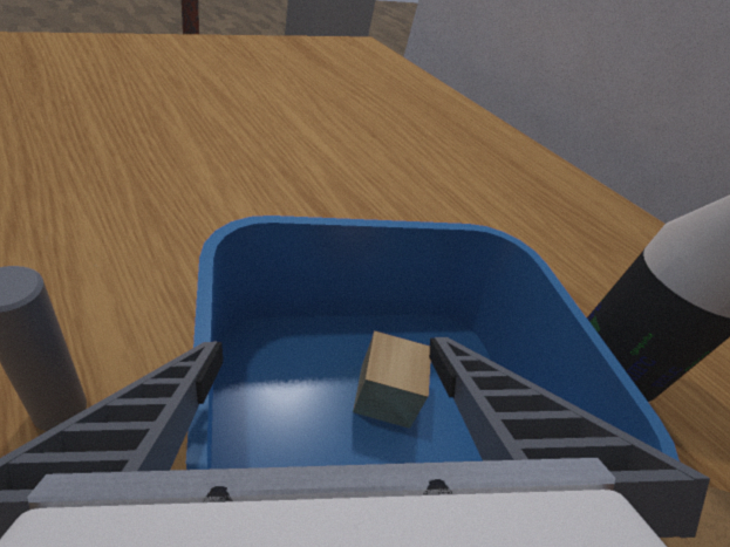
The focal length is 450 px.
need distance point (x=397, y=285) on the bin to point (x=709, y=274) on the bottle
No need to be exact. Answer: 6 inches
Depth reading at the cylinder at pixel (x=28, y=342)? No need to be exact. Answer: 6 inches
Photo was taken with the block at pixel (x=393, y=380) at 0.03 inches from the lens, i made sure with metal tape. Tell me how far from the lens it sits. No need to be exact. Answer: About 9 inches, going by the photo. Is 0.03 inches a typo?
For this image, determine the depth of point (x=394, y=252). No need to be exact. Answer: 10 inches
